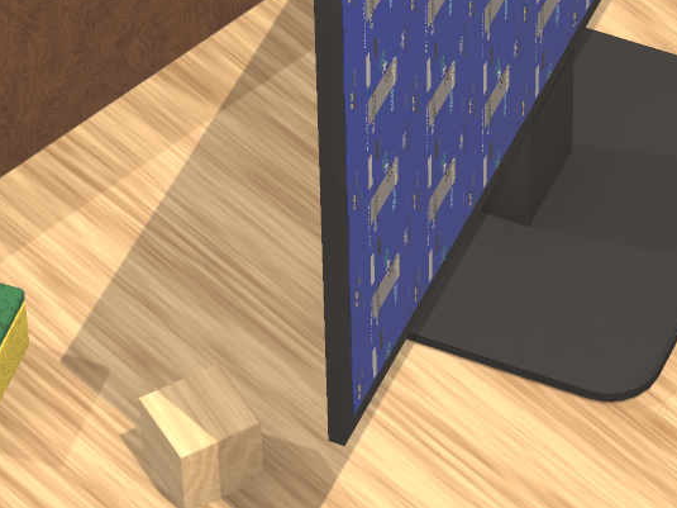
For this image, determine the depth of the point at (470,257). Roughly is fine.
8 ft.
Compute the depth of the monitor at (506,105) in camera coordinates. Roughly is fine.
7 ft.
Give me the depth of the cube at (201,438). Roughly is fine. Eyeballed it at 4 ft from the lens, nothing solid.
8 ft.
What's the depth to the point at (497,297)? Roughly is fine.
8 ft.
